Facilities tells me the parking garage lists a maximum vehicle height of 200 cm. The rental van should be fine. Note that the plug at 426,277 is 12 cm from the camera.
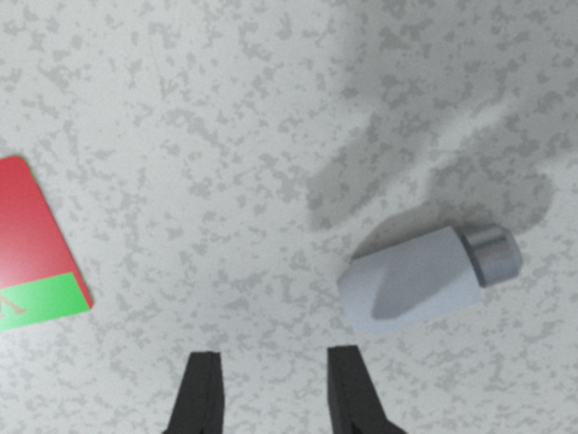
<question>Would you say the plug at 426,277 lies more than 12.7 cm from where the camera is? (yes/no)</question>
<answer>No.</answer>
